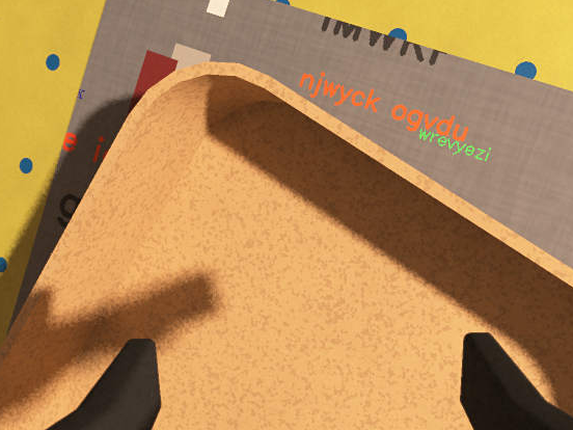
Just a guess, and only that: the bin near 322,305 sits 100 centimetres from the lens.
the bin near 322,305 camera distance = 26.6 centimetres
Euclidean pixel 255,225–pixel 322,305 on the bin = 4.8 centimetres
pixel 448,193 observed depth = 19 centimetres
